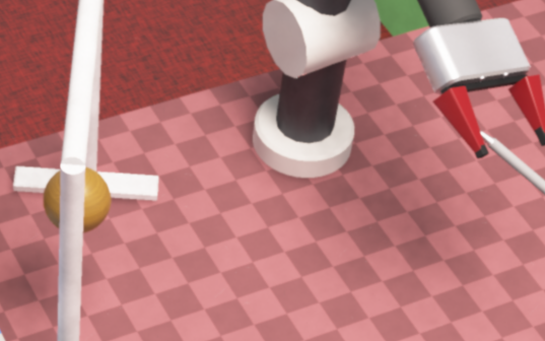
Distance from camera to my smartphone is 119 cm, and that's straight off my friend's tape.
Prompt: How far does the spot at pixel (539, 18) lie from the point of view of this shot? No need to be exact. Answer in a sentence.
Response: The distance between the lens and the spot at pixel (539, 18) is 220 cm.

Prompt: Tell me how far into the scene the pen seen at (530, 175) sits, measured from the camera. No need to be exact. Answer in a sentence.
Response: The distance between the lens and the pen seen at (530, 175) is 162 cm.

